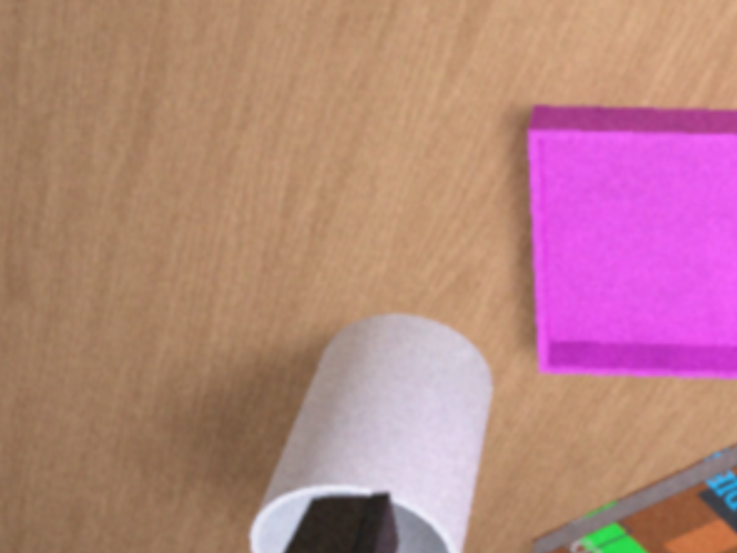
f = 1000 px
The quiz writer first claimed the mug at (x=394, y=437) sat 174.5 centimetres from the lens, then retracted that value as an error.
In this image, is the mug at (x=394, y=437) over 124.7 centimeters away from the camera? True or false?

false

